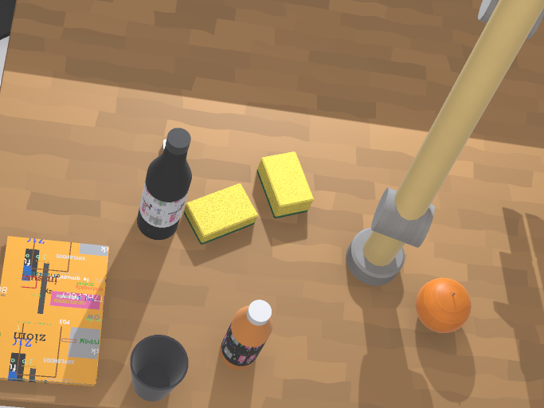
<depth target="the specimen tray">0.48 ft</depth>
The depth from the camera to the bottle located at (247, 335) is 4 ft.
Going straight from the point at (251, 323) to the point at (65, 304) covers 1 ft.
